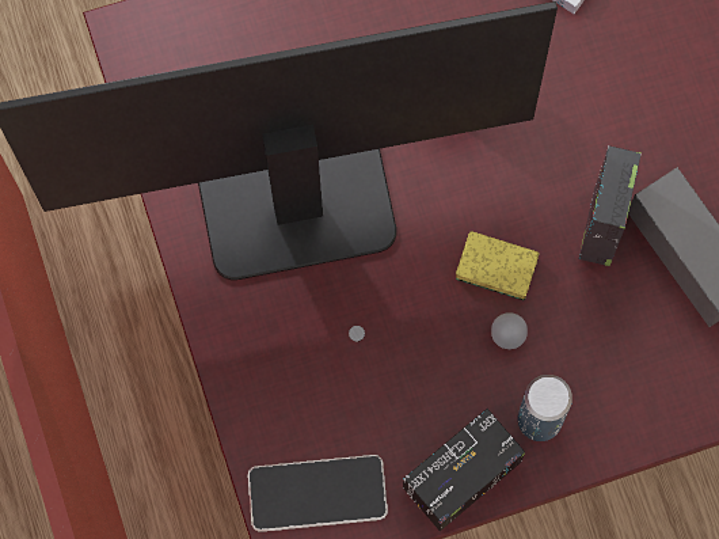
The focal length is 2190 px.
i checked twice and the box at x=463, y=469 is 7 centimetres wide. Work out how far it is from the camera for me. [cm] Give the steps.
True span = 7.0 cm, as given
Endpoints: (443, 446), (484, 493)
Span in pixels = sqrt((484 - 443)^2 + (493 - 446)^2) = 62 px
Depth = focal length * true span / span in pixels = 2190 * 7.0 / 62 = 247.3 cm
